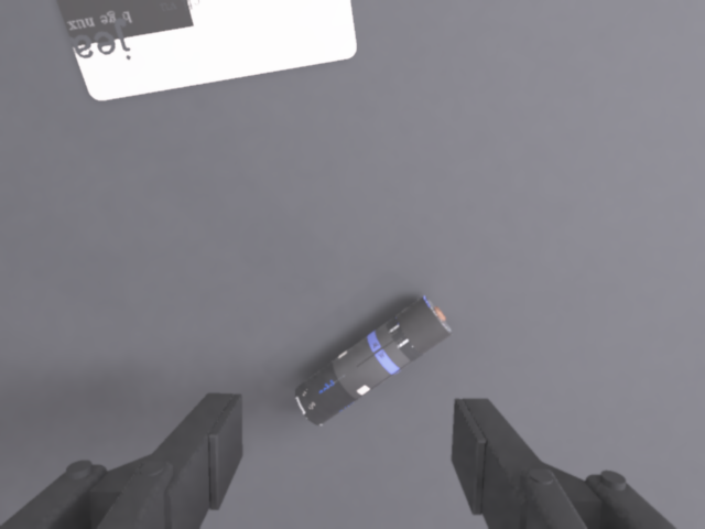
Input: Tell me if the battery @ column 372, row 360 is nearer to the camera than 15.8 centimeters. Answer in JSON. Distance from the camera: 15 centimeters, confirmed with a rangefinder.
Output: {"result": true}
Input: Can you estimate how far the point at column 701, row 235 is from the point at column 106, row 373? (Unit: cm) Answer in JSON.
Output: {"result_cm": 22.6}
